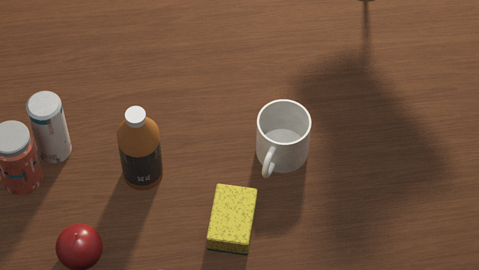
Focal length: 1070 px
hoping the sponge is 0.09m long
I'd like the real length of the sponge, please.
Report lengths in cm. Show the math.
Depth ≈ 161.9 cm
Edges: (226, 252), (237, 186)
Span in the image = sqrt((237 - 226)^2 + (252 - 186)^2) = 67 px
Real span = depth * span in the image / focal length = 161.9 * 67 / 1070 = 10.1 cm
